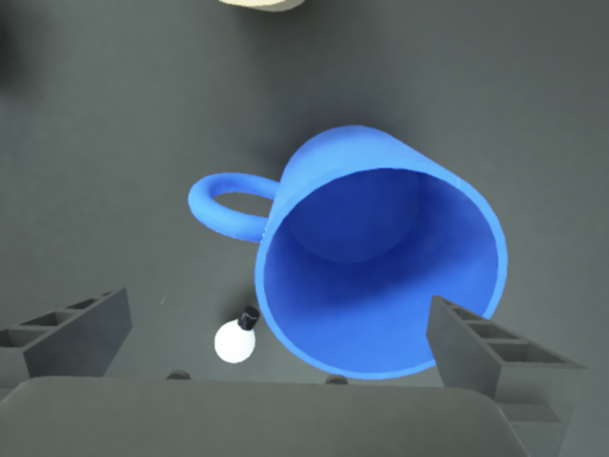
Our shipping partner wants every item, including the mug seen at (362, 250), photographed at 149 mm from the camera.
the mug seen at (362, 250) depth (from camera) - 229 mm
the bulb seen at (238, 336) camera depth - 234 mm
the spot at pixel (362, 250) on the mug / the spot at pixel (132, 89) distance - 164 mm
